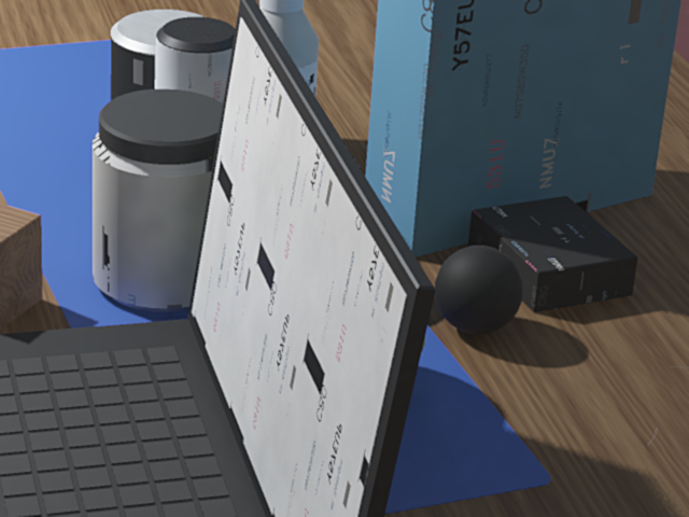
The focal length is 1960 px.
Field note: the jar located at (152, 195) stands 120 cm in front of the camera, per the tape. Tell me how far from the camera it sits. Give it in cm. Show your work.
Depth ≈ 120.0 cm, as given
There's nothing to calculate: the depth is 120.0 cm.
